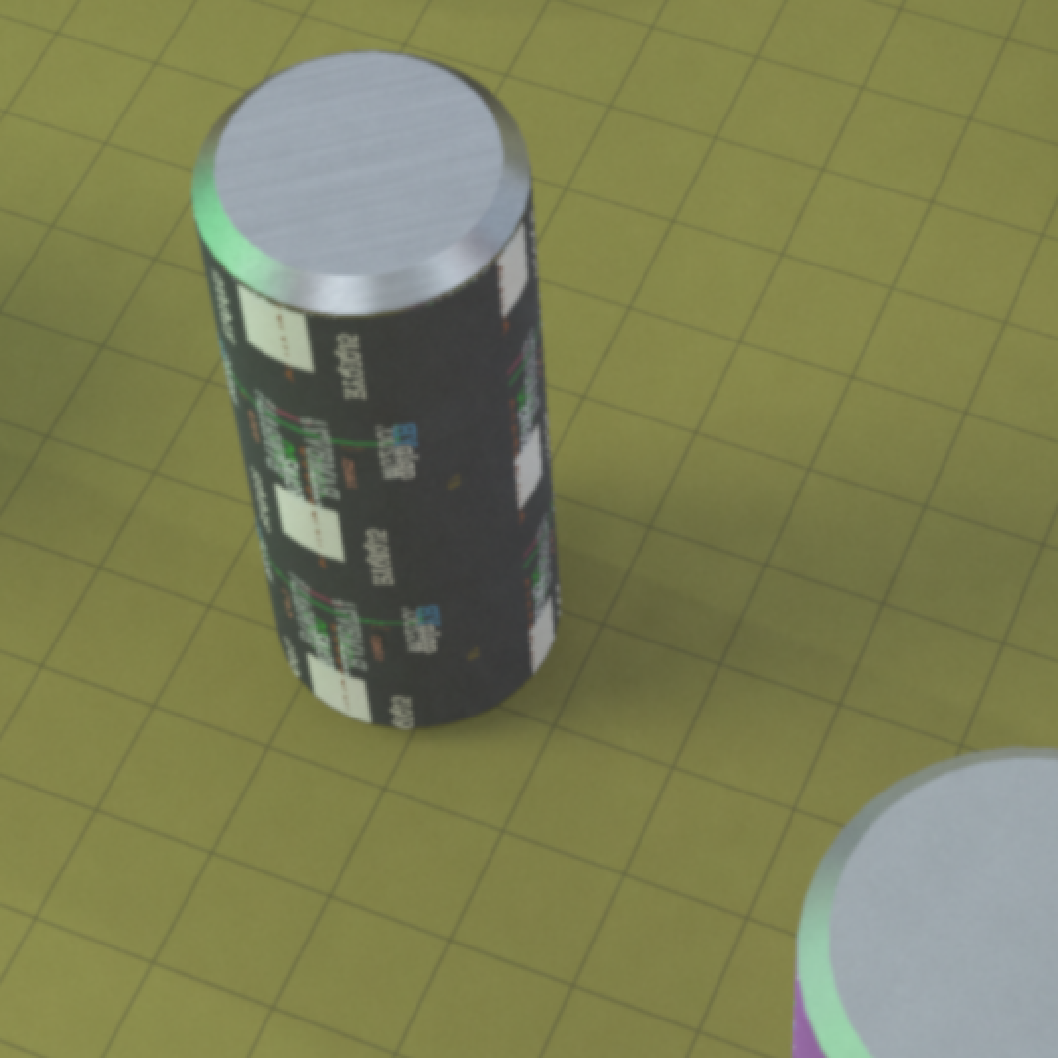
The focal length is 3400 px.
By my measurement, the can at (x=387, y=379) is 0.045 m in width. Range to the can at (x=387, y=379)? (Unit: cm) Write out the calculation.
Real span = 4.5 cm, as given
Edge pixels: (235, 420), (543, 359)
Span in pixels = √((543 − 235)² + (420 − 359)²) = 314 px
Depth = focal length × real span / span in pixels = 3400 × 4.5 / 314 = 48.7 cm
